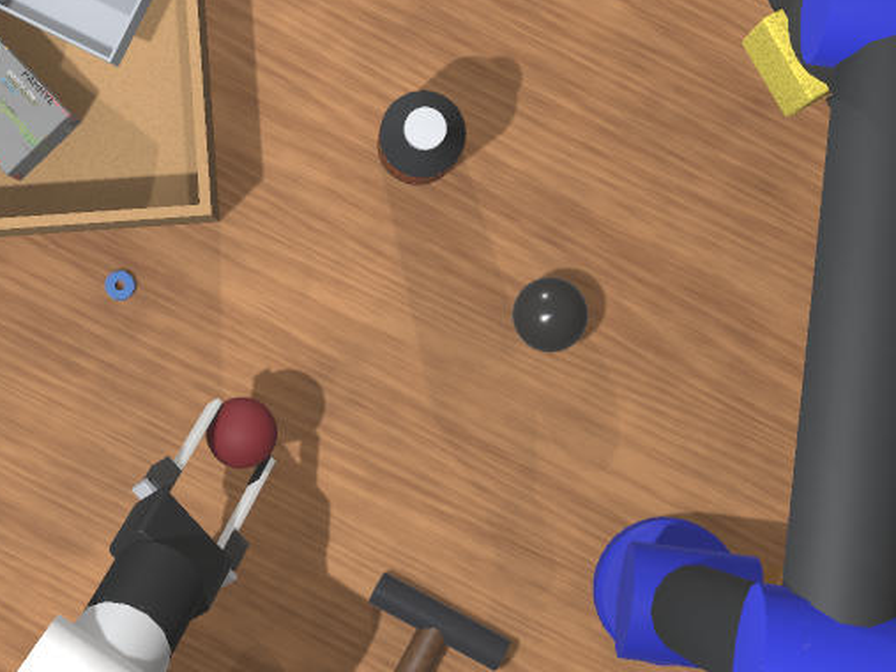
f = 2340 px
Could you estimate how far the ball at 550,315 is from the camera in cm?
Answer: 176
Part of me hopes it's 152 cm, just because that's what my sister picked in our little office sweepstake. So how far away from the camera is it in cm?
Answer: 176
